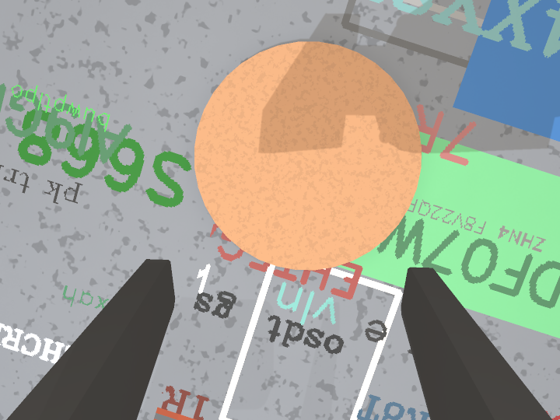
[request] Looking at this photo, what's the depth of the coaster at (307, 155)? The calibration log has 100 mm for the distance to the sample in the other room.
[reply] Around 191 mm
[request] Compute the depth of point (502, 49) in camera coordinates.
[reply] Around 187 mm
